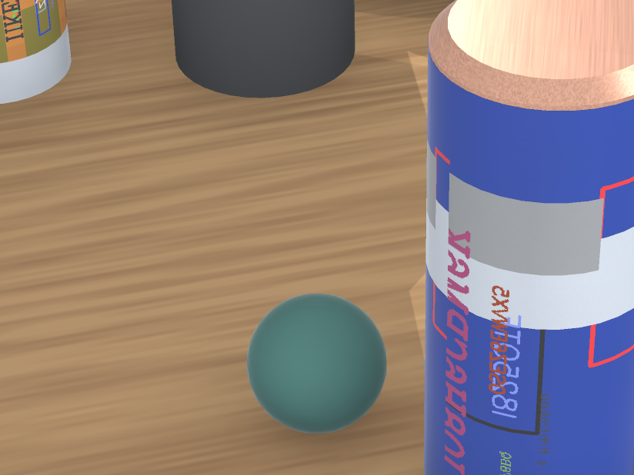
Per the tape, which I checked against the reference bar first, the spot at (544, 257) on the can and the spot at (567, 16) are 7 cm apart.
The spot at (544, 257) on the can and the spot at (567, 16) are 7 cm apart.
